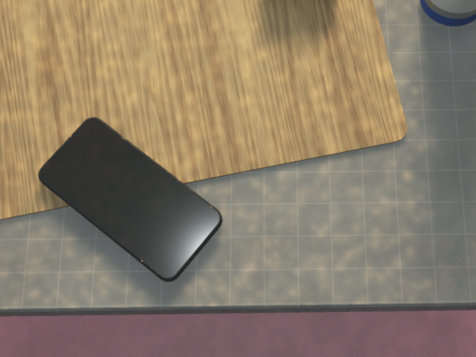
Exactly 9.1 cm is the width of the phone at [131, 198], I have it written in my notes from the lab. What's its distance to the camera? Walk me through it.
Actual span ≈ 9.1 cm, as given
Endpoints: (102, 232), (157, 163)
Span in the image = √((157 - 102)² + (232 - 163)²) = 88 px
Focal length ≈ 870 px
Depth = focal length · actual span / span in the image = 870 · 9.1 / 88 = 90.0 cm
